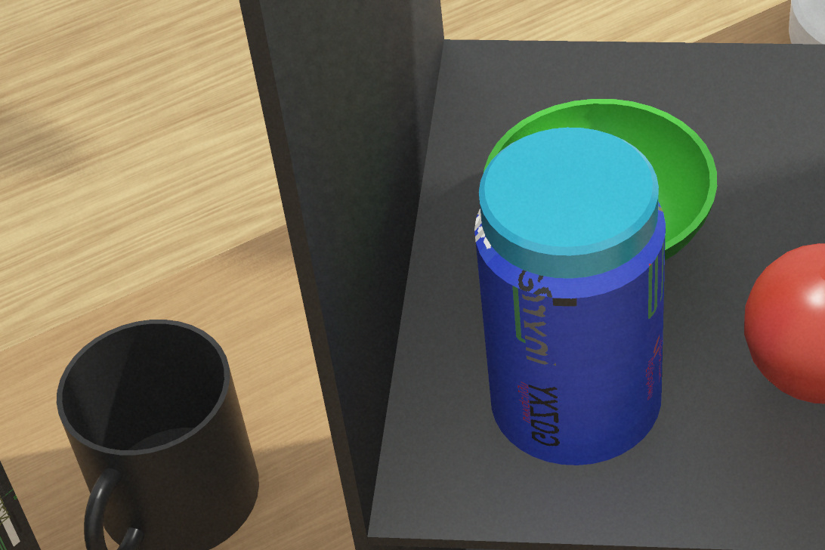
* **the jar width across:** 6.3 cm
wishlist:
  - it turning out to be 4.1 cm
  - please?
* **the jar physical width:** 6.3 cm
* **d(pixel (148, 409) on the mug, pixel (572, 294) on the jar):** 49.5 cm
